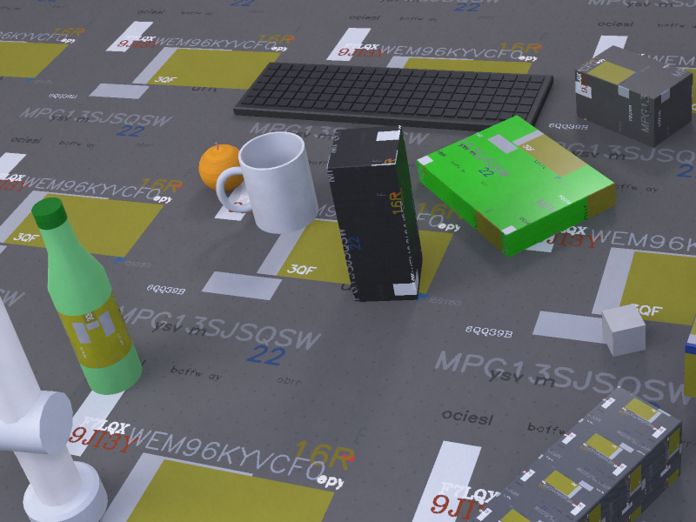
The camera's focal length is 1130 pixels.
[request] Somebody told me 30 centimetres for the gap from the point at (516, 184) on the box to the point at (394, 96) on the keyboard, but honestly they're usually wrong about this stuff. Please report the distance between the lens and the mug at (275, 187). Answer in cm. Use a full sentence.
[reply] Seen from the camera, the mug at (275, 187) lies at a depth of 134.6 centimetres.
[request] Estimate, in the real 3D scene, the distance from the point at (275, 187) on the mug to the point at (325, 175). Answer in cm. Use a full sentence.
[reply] The segment joining the point at (275, 187) on the mug and the point at (325, 175) has a length of 14.1 centimetres.
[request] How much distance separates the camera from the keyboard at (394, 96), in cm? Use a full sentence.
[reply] The distance between the lens and the keyboard at (394, 96) is 156.6 centimetres.
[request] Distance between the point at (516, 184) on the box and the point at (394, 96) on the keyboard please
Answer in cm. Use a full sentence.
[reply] The direct distance between the point at (516, 184) on the box and the point at (394, 96) on the keyboard works out to 30.2 centimetres.
